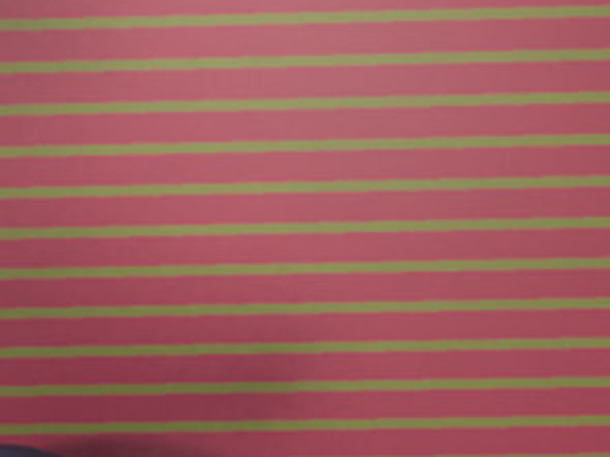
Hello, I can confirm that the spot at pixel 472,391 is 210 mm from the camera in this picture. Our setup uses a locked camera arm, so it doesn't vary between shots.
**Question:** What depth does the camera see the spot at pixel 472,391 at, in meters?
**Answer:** 0.21 m

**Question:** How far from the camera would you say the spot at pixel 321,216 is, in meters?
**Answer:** 0.199 m

